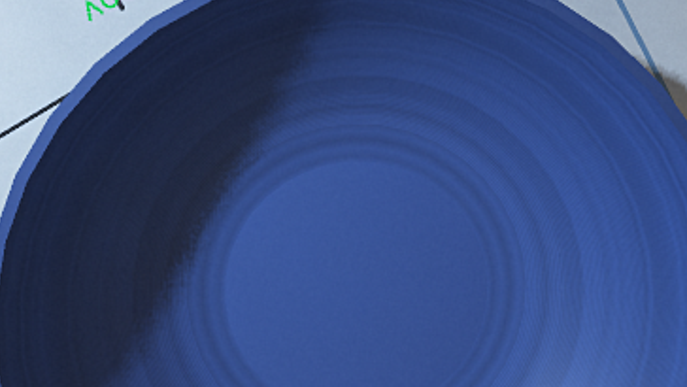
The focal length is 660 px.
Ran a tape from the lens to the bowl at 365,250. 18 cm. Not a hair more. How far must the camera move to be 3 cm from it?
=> 15 cm
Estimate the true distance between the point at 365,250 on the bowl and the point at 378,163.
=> 2.4 cm
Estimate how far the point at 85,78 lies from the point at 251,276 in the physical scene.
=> 7.1 cm
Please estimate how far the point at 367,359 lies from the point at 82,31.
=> 11.6 cm
